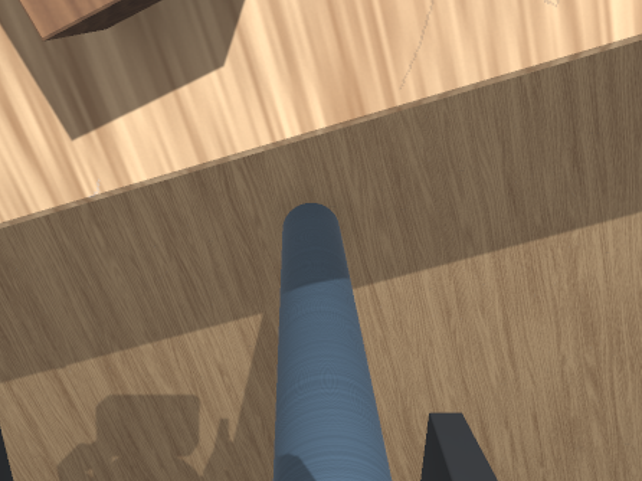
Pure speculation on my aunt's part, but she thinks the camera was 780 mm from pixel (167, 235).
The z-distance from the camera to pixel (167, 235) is 961 mm.
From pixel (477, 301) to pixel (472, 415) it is 233 mm.
